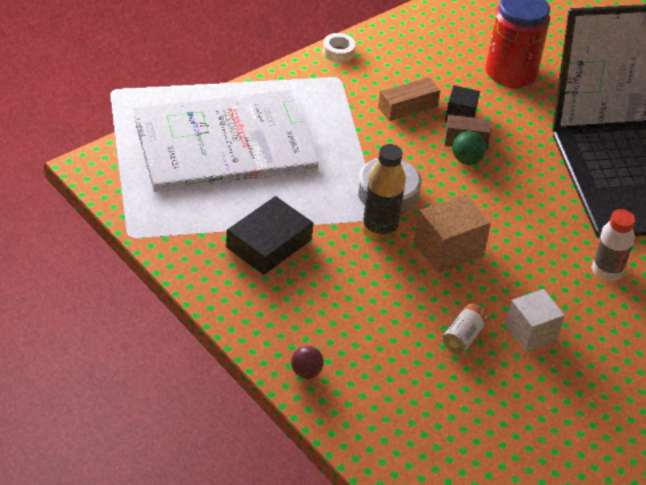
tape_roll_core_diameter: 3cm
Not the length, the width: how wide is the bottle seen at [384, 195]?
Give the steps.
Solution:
Distance ≈ 196.4 cm
Endpoints: (366, 190), (402, 195)
Size in the image = √((402 - 366)² + (195 - 190)²) = 36 px
Focal length ≈ 1520 px
Actual size = distance · size in the image / focal length = 196.4 · 36 / 1520 = 4.7 cm
